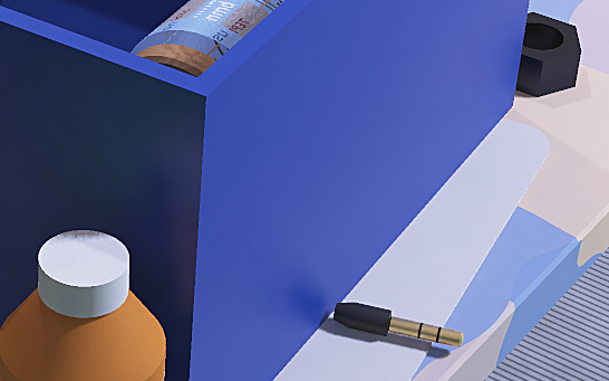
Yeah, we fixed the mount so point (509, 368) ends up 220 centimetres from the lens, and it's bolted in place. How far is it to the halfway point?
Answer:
110 centimetres
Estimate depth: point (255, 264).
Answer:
76.9 centimetres
